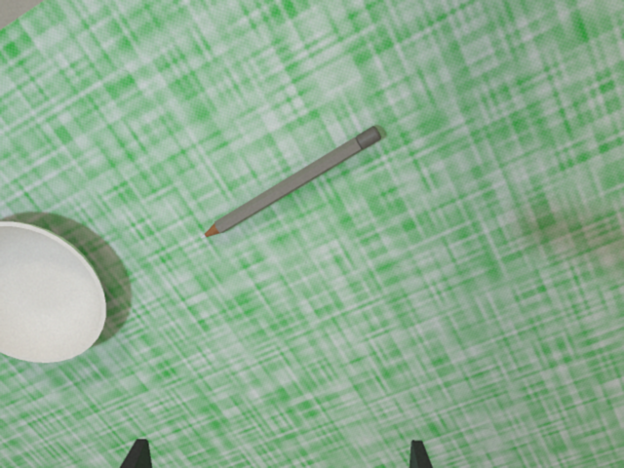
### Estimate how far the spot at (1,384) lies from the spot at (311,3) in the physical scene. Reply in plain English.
The distance is about 363 millimeters.

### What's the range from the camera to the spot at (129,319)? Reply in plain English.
403 millimeters.

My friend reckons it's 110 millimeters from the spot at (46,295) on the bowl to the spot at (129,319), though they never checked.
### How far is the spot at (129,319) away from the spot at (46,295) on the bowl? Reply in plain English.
They're about 58 millimeters apart.

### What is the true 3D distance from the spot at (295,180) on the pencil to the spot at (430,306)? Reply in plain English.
~129 millimeters

